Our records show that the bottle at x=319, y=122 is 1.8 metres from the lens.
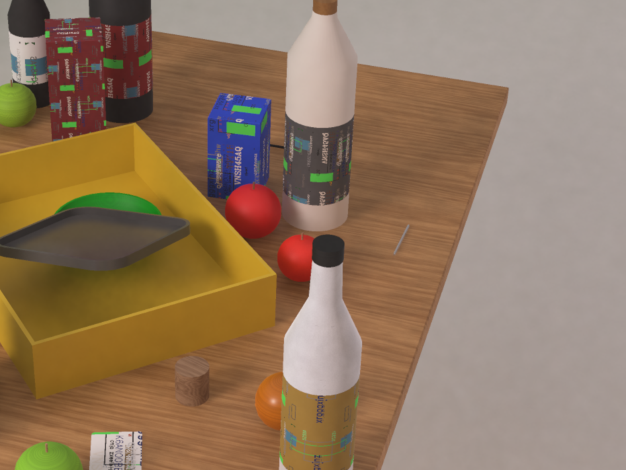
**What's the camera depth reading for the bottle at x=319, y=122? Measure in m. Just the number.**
1.8

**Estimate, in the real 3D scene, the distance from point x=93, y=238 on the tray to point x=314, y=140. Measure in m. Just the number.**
0.29

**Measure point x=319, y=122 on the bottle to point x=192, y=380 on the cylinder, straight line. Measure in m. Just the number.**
0.39

